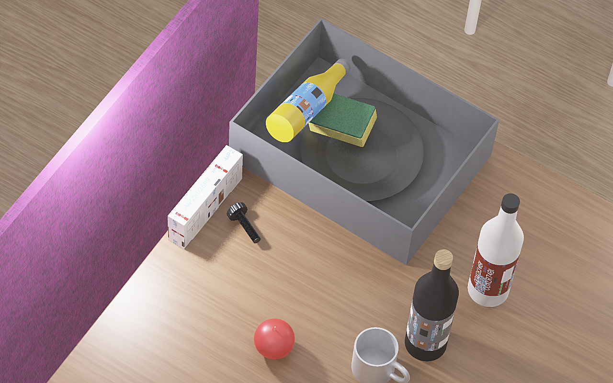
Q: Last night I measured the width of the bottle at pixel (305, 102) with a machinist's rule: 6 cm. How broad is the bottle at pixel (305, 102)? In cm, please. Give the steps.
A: True size = 6.0 cm, as given
So the width is 6.0 cm.
